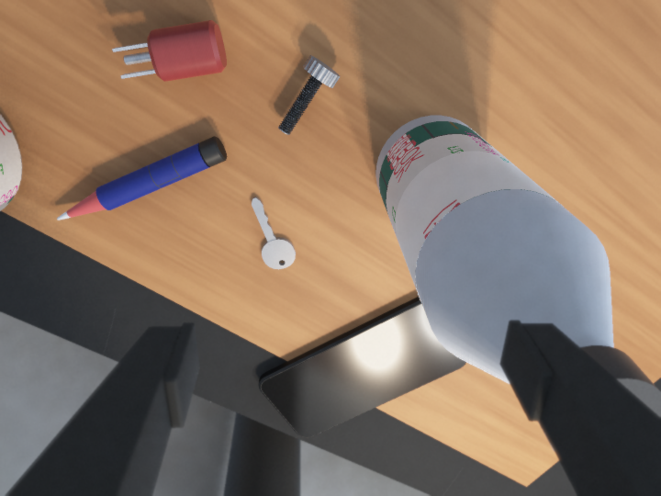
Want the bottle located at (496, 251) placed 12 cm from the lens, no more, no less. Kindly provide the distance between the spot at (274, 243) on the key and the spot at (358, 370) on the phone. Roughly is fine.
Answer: Around 11 cm, point to point.
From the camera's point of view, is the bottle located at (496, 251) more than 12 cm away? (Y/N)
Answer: Y
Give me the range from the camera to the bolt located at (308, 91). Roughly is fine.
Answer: 28 cm, roughly.
